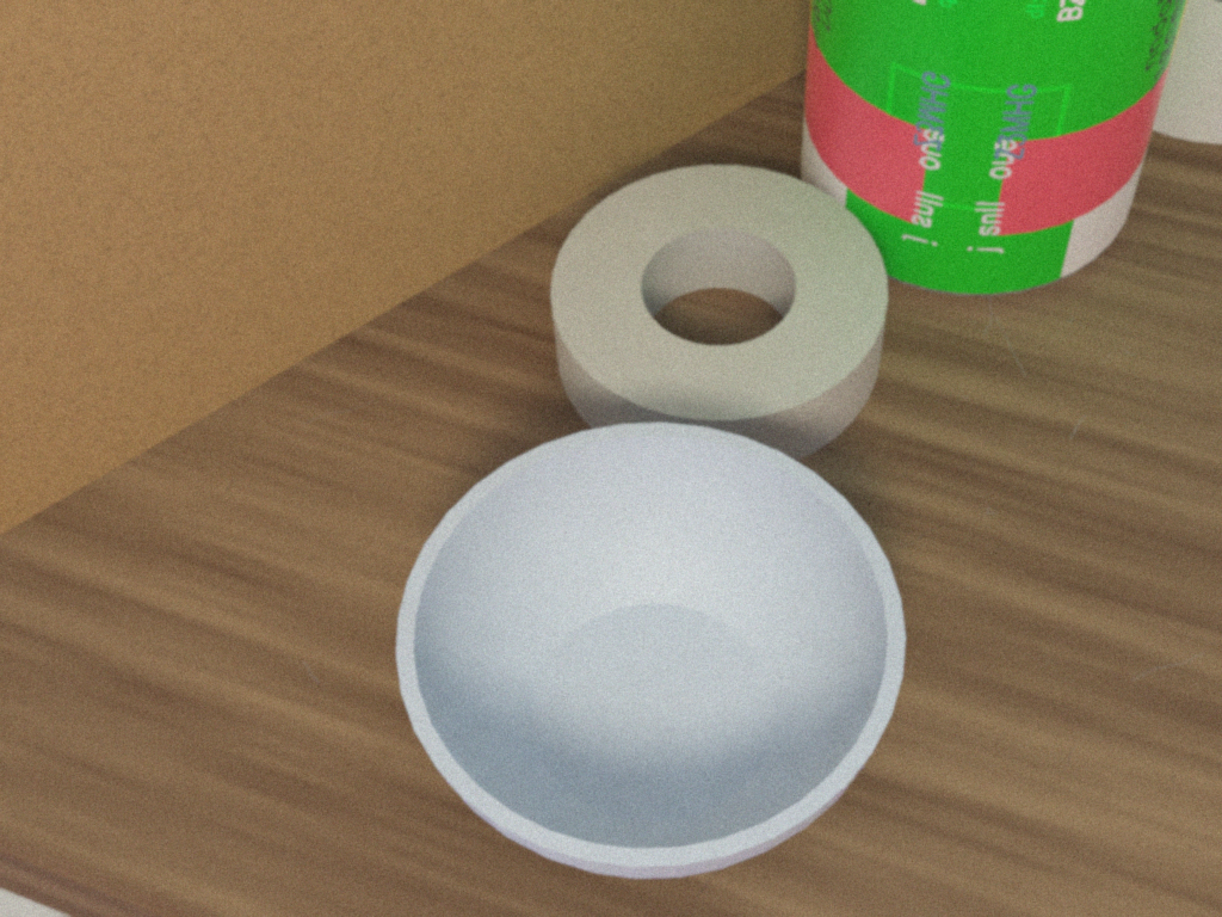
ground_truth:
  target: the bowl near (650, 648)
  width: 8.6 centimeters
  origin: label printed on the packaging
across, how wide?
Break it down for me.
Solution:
Physical span ≈ 8.6 cm (from the question)
No estimate is needed, so the answer is 8.6 cm.
